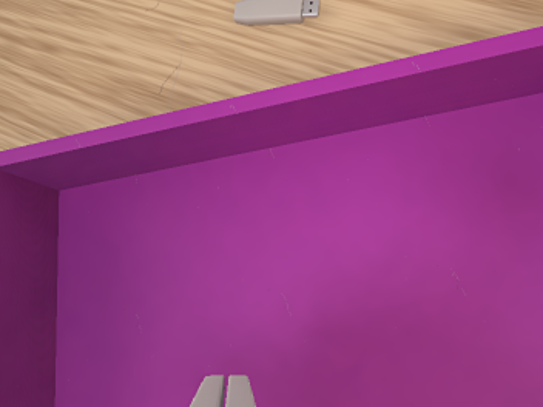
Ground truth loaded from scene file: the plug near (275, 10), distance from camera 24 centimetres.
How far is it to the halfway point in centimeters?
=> 12
